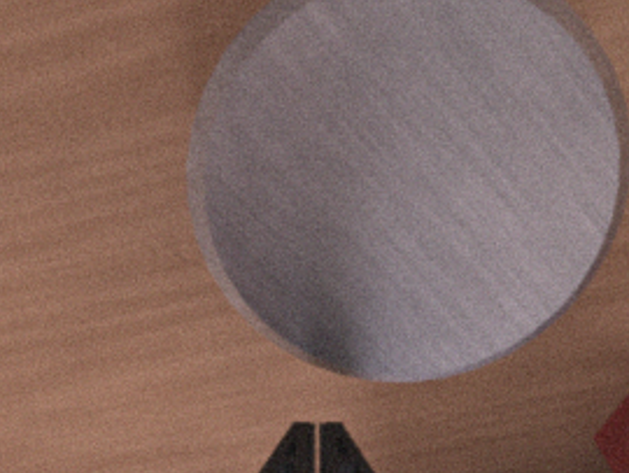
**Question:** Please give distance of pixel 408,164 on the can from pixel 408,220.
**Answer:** About 1.1 centimetres

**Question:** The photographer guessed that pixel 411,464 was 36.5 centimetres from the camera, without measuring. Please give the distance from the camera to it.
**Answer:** About 18.7 centimetres

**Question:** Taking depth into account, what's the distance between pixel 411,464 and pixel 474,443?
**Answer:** About 1.9 centimetres

